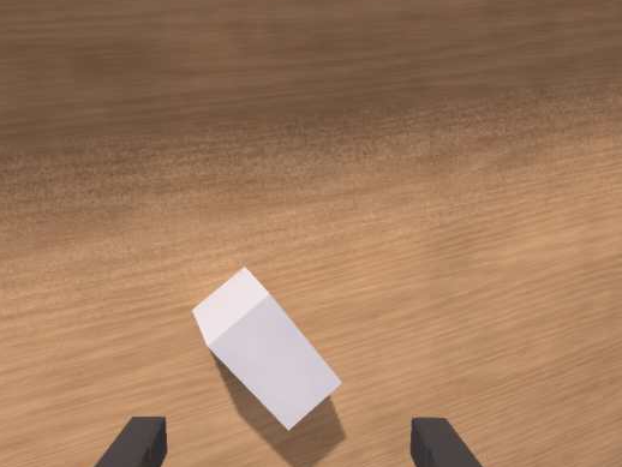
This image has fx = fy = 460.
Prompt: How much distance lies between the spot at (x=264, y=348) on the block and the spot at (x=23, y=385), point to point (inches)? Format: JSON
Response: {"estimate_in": 3.8}

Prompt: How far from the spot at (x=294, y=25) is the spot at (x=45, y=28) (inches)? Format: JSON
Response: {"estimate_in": 3.5}

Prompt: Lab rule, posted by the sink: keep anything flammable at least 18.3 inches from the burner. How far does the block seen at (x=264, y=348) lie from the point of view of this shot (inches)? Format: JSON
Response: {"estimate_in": 6.6}

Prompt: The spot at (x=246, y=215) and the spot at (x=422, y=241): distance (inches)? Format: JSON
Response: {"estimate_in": 3.6}

